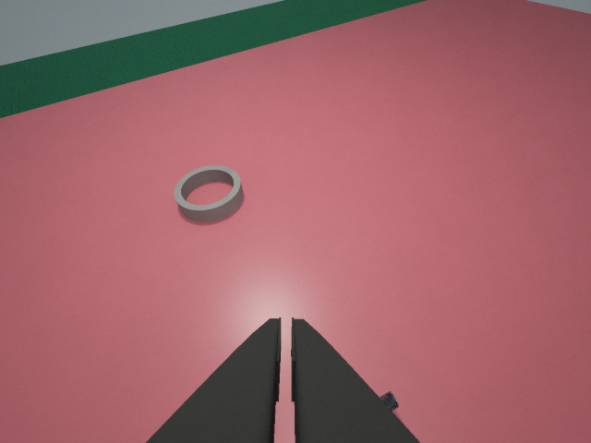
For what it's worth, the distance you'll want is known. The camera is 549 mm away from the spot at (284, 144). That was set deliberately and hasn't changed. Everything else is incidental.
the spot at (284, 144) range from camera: 549 mm
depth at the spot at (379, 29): 903 mm
